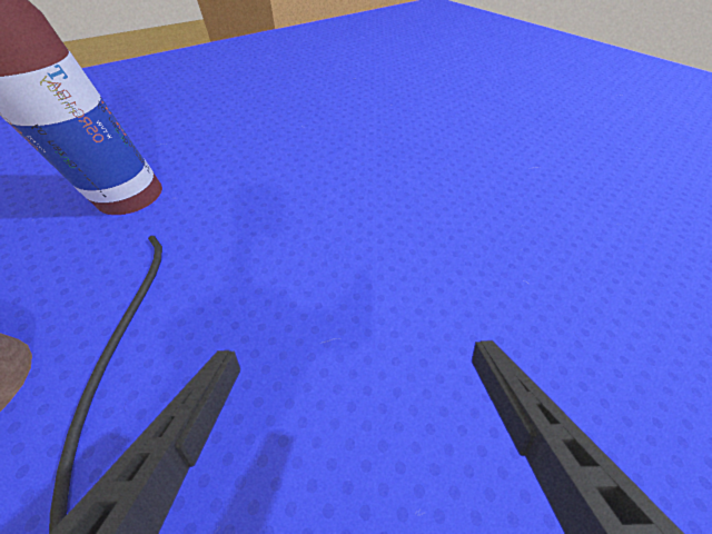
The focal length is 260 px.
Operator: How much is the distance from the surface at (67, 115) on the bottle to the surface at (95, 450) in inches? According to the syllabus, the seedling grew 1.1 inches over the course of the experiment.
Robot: Roughly 8.1 inches.
